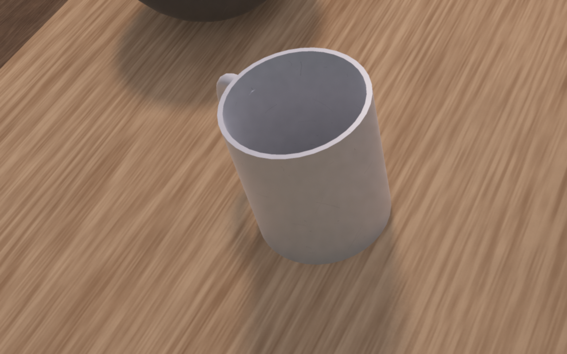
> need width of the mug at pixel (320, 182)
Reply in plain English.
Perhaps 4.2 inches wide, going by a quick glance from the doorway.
For the mug at pixel (320, 182), the width is 3.2 inches.
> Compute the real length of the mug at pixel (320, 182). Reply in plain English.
Along its longest axis, the mug at pixel (320, 182) measures 4.9 inches.
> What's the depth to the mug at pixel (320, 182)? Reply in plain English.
Seen from the camera, the mug at pixel (320, 182) lies at a depth of 15.2 inches.
